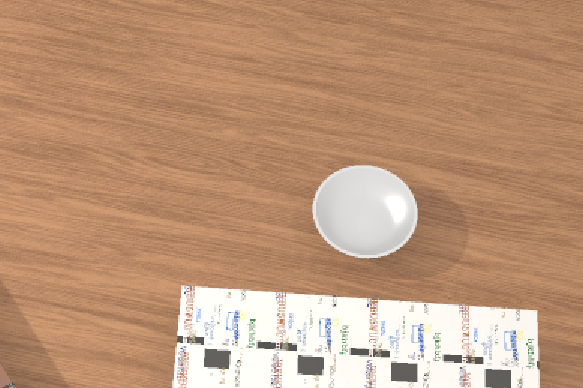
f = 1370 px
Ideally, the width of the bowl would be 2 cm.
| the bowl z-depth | 125 cm |
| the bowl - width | 9 cm |
